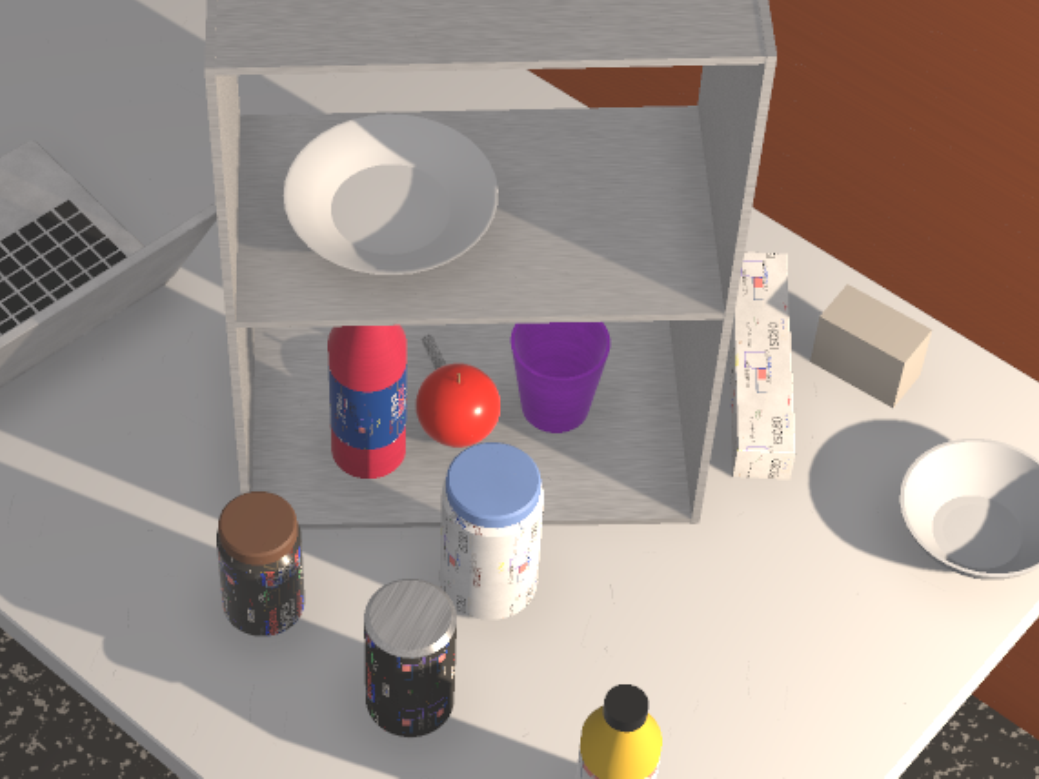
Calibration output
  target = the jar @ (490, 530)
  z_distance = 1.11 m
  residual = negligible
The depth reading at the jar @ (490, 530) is 1.11 m.
